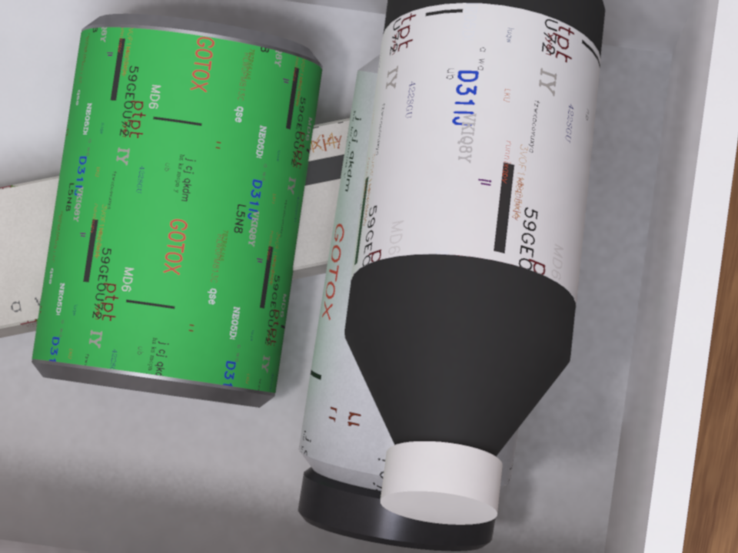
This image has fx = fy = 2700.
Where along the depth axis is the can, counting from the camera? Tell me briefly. 786 mm.
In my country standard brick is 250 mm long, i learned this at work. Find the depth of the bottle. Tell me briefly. Approximately 682 mm.
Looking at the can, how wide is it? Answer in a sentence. I'd put it at 73 mm.
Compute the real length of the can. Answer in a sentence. It's 110 mm long.
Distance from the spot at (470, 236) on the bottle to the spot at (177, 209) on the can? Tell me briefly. Approximately 135 mm.
